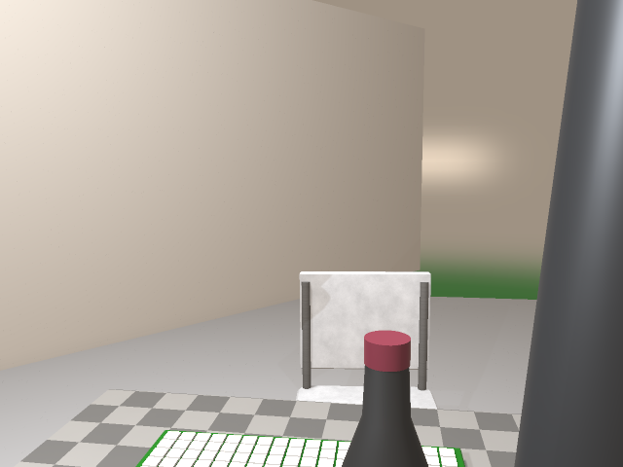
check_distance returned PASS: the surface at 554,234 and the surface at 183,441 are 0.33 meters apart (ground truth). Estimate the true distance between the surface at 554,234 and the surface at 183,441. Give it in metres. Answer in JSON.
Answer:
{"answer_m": 0.33}
